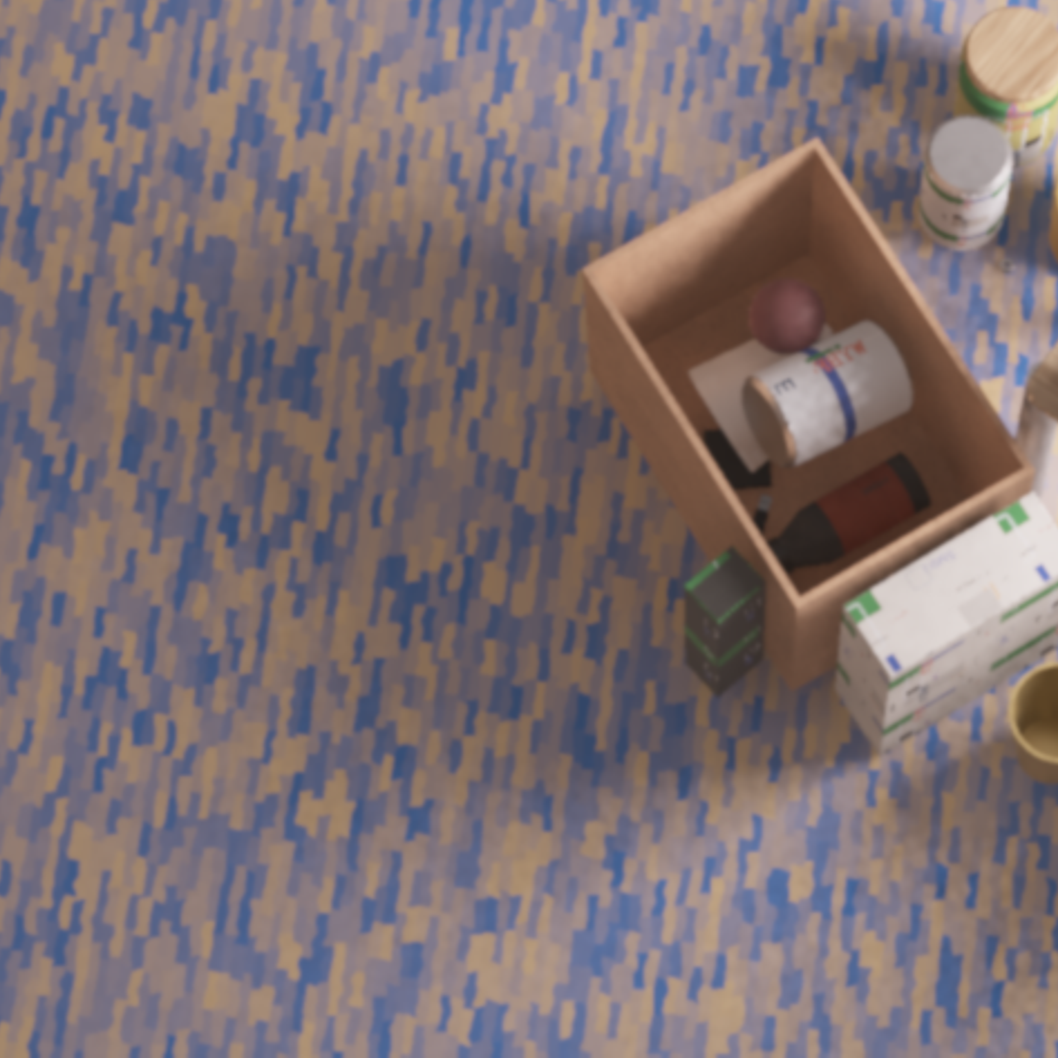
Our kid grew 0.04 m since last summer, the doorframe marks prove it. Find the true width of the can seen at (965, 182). 0.07 m
